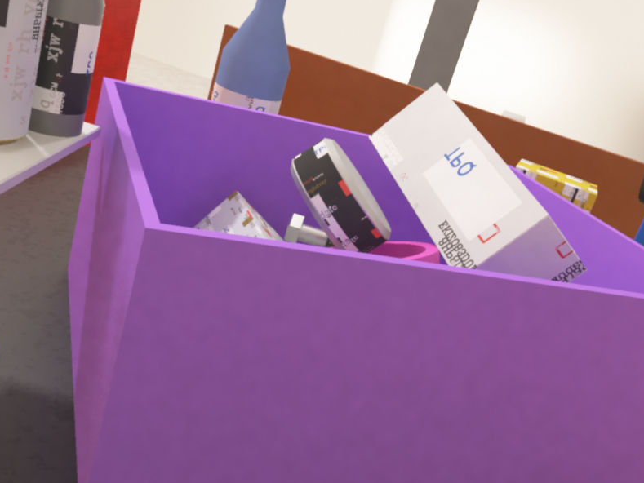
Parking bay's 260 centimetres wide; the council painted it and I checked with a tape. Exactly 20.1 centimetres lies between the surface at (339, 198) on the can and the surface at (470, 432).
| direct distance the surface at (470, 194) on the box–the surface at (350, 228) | 11.3 centimetres. |
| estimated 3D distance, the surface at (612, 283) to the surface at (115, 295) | 48 centimetres. |
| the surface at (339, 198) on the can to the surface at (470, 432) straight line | 20.1 centimetres. |
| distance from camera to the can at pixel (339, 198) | 58.1 centimetres. |
